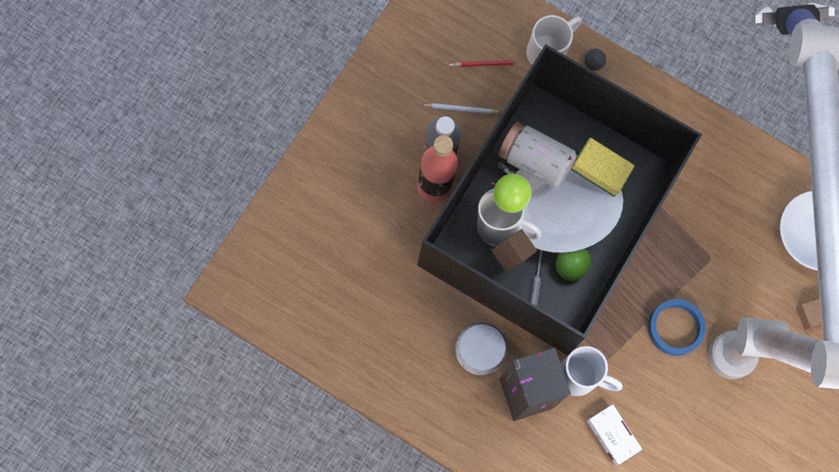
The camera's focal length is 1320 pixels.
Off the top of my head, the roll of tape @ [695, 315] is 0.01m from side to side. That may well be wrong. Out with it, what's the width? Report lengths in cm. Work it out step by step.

Depth ≈ 224.0 cm
Opposite edges: (656, 347), (696, 307)
Span in pixels = √((696 − 656)² + (347 − 307)²) = 57 px
Physical span = depth × span in pixels / focal length = 224.0 × 57 / 1320 = 9.7 cm
